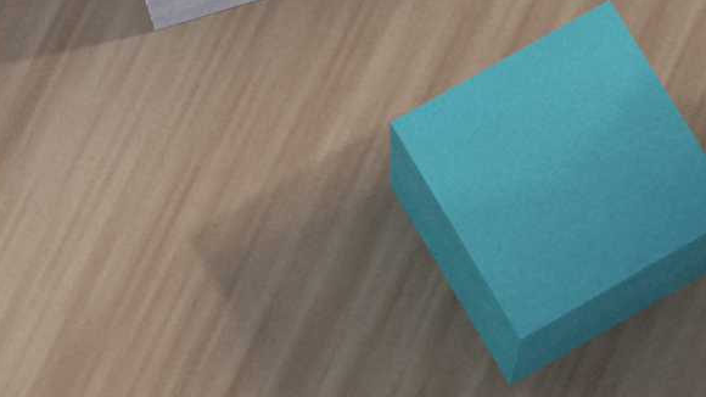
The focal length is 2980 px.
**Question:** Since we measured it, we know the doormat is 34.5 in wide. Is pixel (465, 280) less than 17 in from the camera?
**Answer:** no

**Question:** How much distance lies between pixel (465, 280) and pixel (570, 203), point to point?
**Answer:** Looks like 1.1 in.

